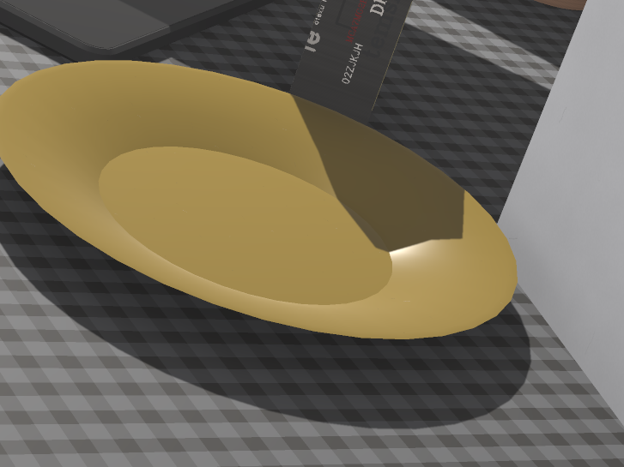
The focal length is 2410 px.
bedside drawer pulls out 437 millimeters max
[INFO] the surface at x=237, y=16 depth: 908 millimeters
